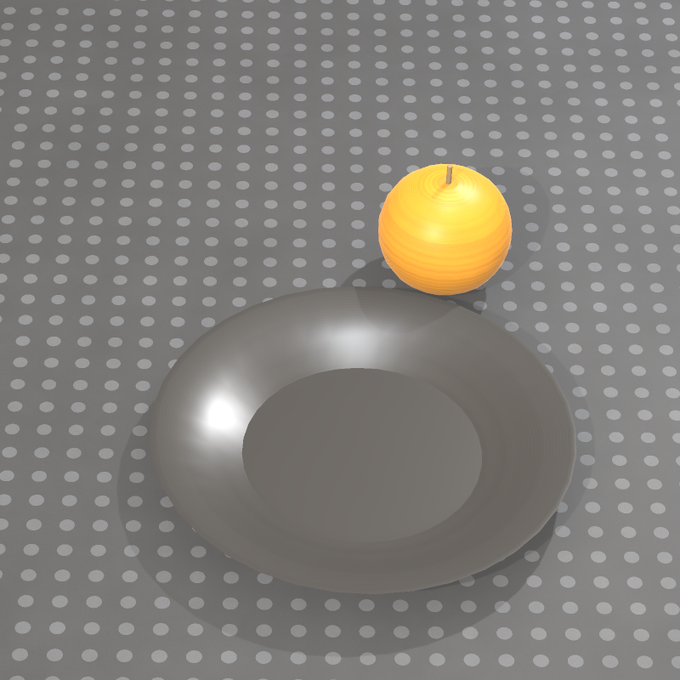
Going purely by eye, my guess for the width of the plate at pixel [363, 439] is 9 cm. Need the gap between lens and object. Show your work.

Actual size ≈ 18.5 cm
Edge pixels: (150, 440), (575, 440)
Size in the image = 575 − 150 = 425 px
Focal length ≈ 2450 px
Depth = focal length × actual size ÷ size in the image = 2450 × 18.5 ÷ 425 = 106.6 cm
